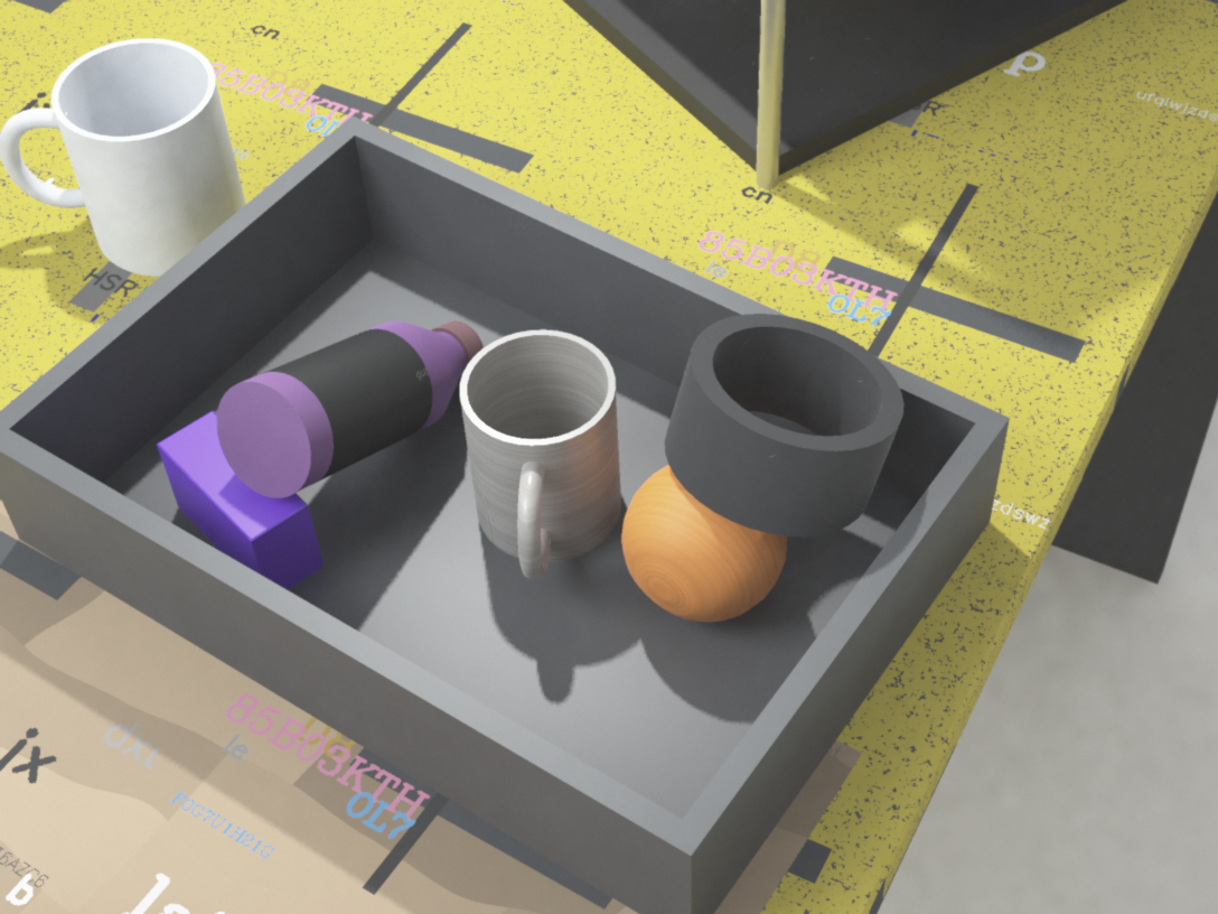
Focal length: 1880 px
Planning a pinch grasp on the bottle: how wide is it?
5.2 cm
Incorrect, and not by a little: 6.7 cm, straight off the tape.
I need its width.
6.7 cm
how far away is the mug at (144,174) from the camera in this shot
121.7 cm
